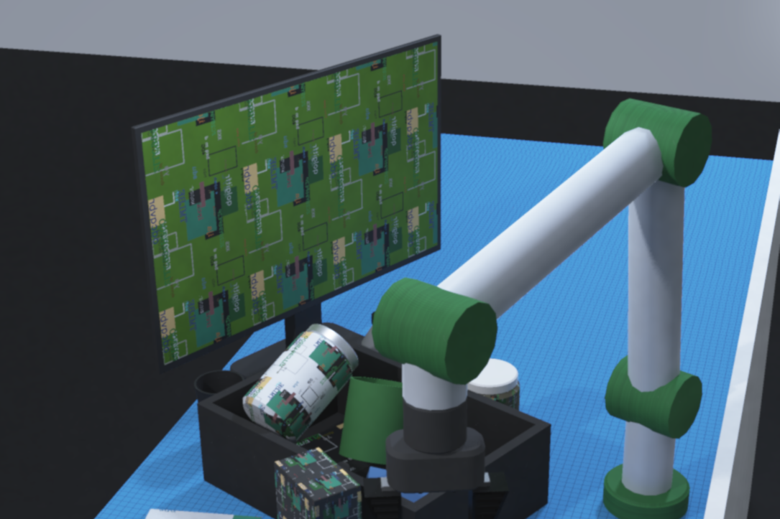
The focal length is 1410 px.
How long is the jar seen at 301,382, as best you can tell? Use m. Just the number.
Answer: 0.15
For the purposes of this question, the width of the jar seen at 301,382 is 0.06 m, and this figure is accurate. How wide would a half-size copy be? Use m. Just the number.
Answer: 0.03
